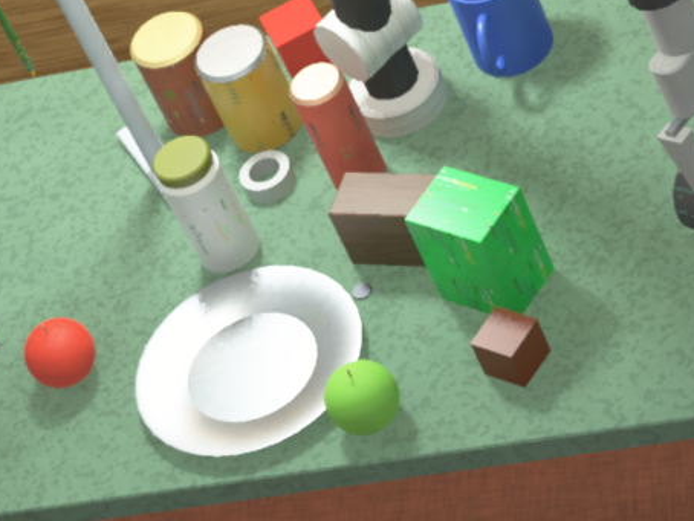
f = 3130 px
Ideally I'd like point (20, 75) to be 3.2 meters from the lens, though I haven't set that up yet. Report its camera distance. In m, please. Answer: ~3.5 meters
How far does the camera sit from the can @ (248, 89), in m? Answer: ~3 meters
